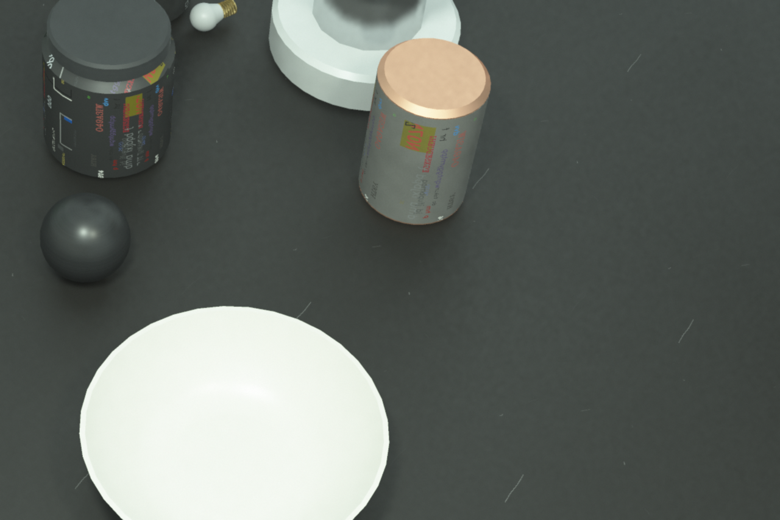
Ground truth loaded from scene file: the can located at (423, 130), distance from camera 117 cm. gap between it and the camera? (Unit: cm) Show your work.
Distance from the camera: about 117.0 cm, as given
Answer: 117.0 cm
